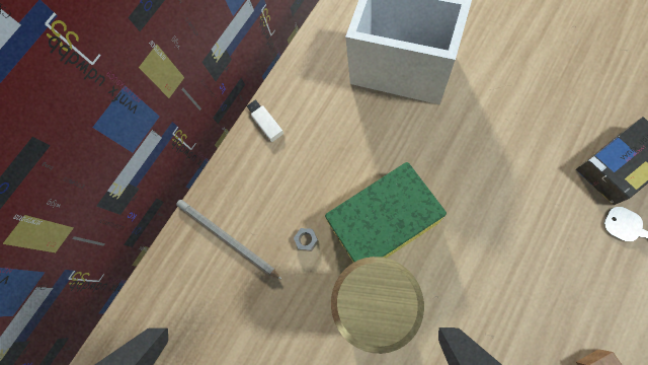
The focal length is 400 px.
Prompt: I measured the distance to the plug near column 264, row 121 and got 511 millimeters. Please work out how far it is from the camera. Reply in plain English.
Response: The plug near column 264, row 121 has a depth from the camera of 511 millimeters.

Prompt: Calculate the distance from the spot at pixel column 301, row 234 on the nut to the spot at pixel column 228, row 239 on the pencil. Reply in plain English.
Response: The direct distance between the spot at pixel column 301, row 234 on the nut and the spot at pixel column 228, row 239 on the pencil works out to 88 millimeters.

